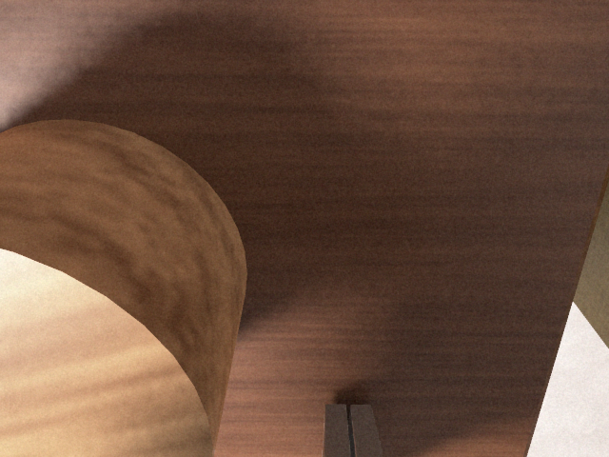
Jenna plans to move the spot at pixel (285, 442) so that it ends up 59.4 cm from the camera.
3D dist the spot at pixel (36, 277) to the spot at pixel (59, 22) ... 4 cm
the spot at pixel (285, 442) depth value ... 10.7 cm
